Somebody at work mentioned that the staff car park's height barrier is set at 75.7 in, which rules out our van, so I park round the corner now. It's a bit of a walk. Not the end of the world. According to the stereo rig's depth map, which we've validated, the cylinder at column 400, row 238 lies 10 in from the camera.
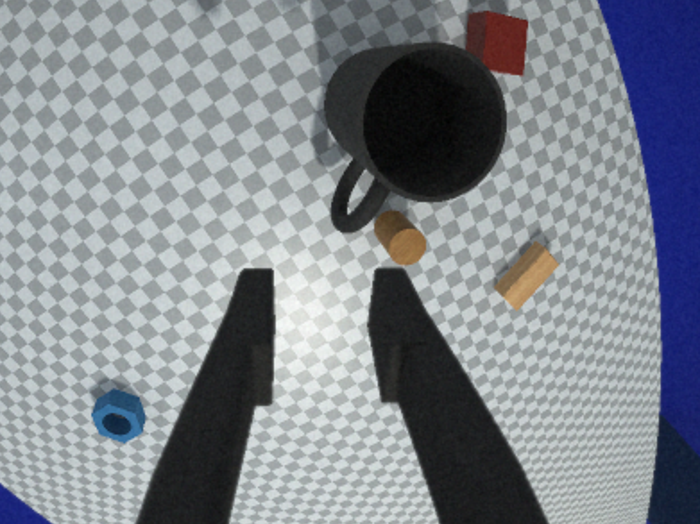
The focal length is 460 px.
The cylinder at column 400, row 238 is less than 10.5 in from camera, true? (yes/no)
Yes
